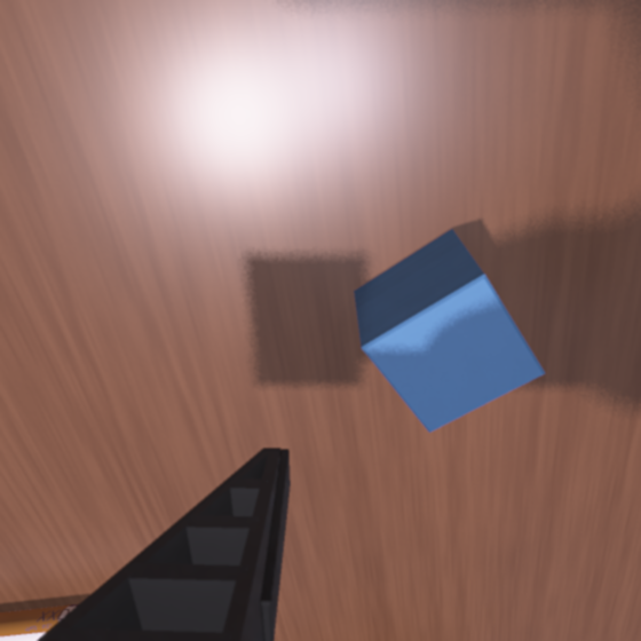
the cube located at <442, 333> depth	9.5 cm
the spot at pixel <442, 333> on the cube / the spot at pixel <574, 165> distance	4.8 cm
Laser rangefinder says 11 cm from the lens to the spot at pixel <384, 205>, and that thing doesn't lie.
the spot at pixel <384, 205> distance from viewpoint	11 cm
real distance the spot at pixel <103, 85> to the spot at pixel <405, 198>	6.5 cm
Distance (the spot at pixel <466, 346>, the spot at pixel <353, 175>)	4.3 cm
